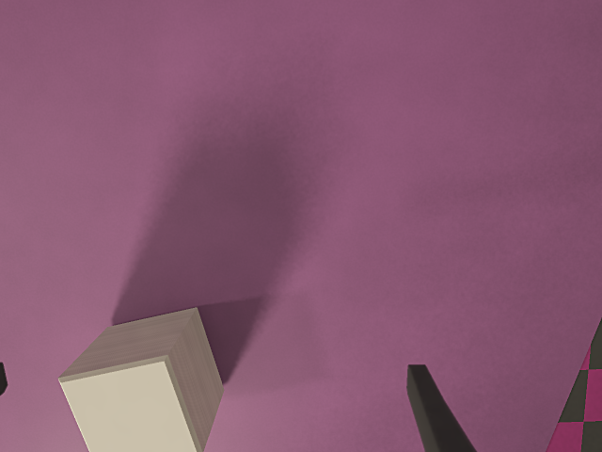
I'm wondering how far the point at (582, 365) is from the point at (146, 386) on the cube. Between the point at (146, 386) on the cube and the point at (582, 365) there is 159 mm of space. 159 mm
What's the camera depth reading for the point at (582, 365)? 172 mm
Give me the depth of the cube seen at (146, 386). 138 mm
